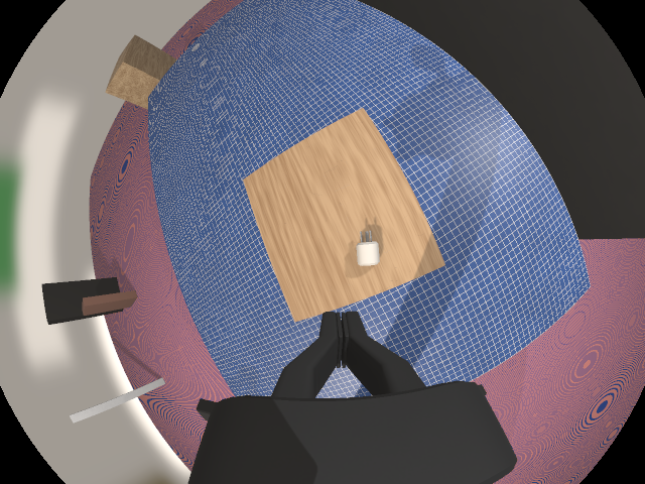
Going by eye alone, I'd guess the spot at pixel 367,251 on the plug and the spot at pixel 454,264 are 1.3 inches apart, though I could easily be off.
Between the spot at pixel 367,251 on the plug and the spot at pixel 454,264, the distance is 5 inches.
